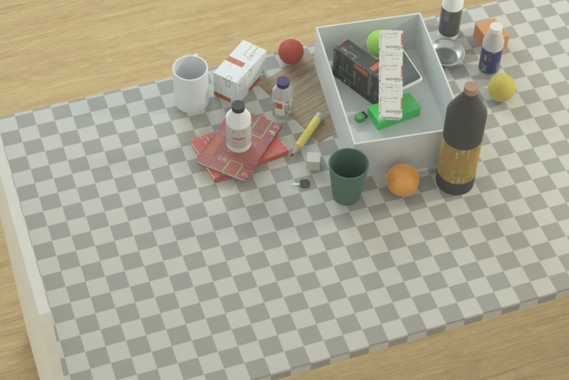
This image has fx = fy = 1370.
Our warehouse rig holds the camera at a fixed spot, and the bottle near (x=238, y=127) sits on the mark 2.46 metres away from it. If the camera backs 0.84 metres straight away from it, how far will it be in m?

It works out to 3.3 metres.

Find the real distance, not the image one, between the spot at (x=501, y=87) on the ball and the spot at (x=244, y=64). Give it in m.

The Euclidean distance from the spot at (x=501, y=87) on the ball to the spot at (x=244, y=64) measures 0.49 metres.

